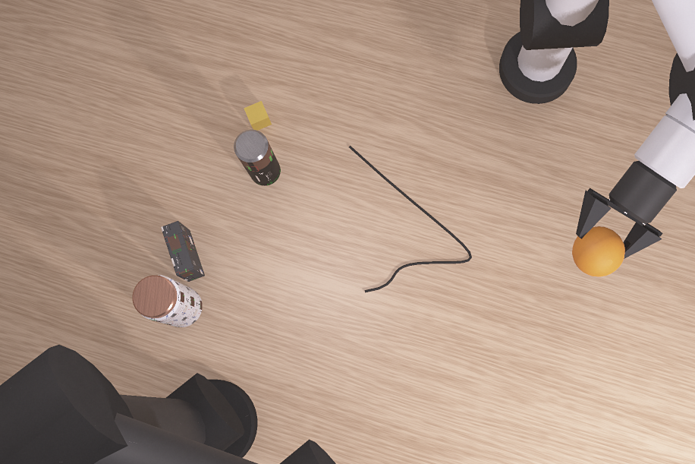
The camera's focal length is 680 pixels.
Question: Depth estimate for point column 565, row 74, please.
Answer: 116.3 cm

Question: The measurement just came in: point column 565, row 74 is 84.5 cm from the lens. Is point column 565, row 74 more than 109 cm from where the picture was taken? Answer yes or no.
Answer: no

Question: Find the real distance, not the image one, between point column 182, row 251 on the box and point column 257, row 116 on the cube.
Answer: 19.2 cm

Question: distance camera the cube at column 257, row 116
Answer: 85.7 cm

